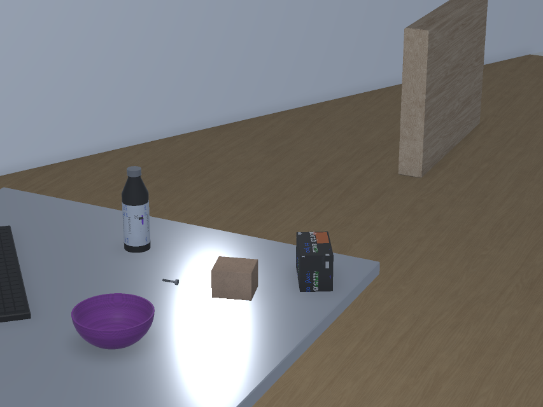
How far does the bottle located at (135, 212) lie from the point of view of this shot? Depth: 2.6 m.
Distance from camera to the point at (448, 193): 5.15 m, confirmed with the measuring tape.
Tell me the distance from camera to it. Depth: 5.15 m.
